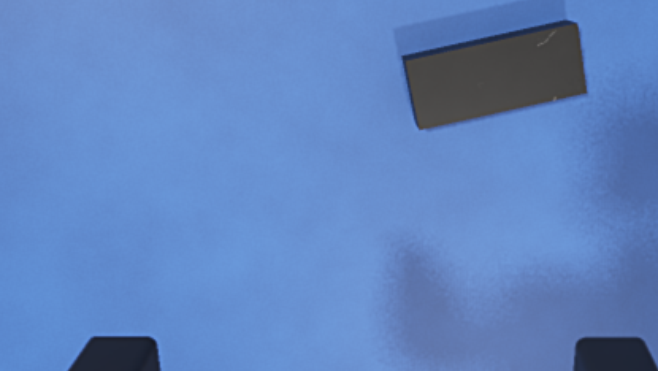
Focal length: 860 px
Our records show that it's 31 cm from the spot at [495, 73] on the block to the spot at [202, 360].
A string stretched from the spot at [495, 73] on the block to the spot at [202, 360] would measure 31 cm.
